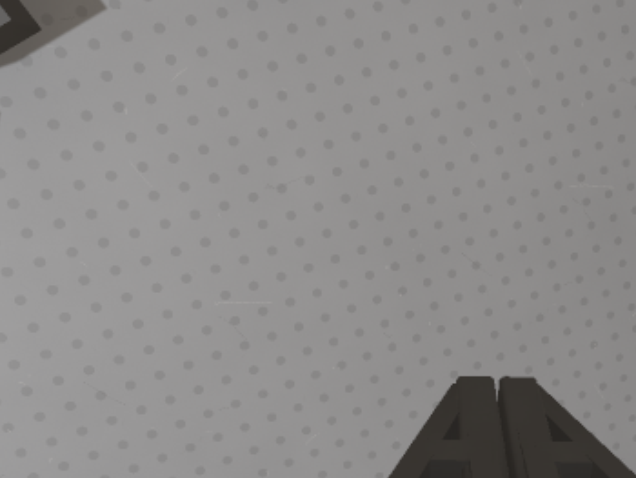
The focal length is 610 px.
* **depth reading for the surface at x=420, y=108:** 9 in
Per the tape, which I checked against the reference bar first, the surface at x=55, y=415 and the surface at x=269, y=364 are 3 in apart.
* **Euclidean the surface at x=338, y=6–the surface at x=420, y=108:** 2 in
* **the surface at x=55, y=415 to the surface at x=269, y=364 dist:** 3 in
